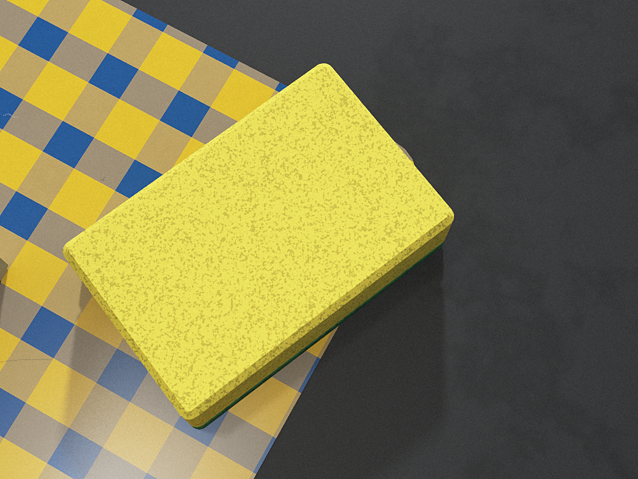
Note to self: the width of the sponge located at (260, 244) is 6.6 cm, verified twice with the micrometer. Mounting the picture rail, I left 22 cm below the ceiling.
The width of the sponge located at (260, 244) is 6.6 cm.
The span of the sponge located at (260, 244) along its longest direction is 9.6 cm.
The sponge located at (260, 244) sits 30.8 cm from the camera.
